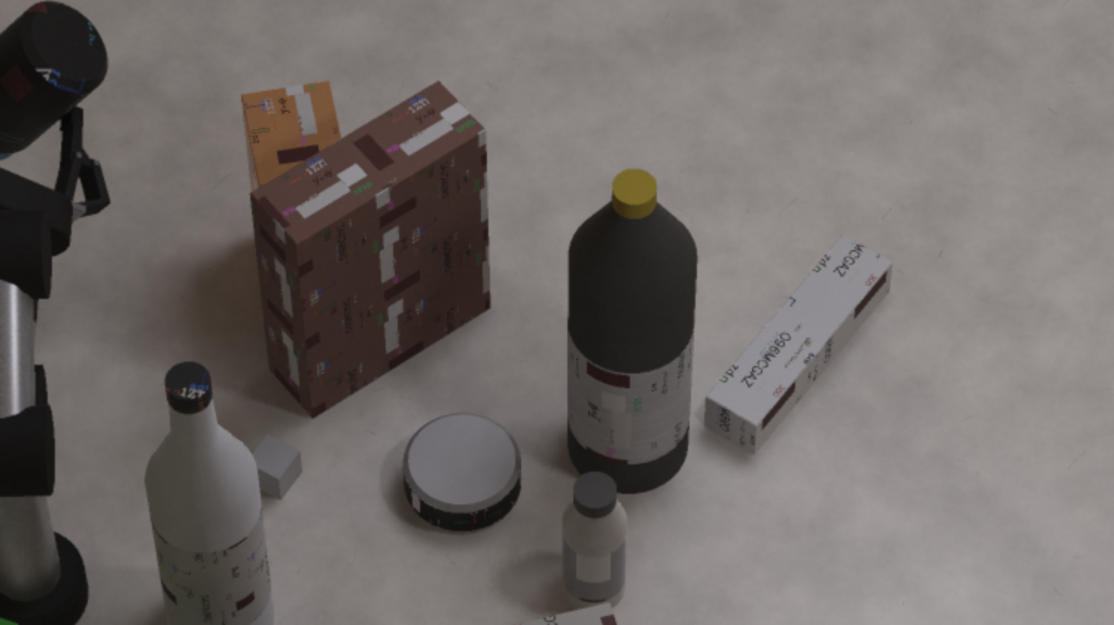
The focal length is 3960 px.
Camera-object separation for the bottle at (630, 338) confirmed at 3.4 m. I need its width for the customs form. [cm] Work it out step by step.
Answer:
Distance from the camera = 340.0 cm, as given
Endpoints: (568, 331), (693, 331)
Size in the image = 693 − 568 = 125 px
Real size = distance from the camera × size in the image ÷ focal length = 340.0 × 125 ÷ 3960 = 10.7 cm
